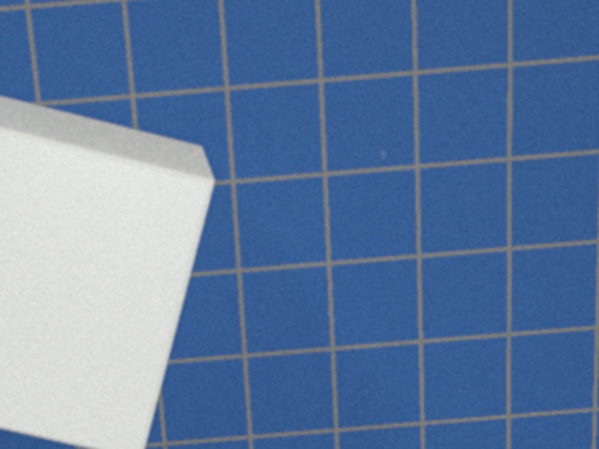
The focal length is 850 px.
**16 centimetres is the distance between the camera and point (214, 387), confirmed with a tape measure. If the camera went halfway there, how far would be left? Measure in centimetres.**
Going by the figure you gave, it's 8 cm.

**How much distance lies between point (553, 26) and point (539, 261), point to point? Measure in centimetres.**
I get 4.2 cm.

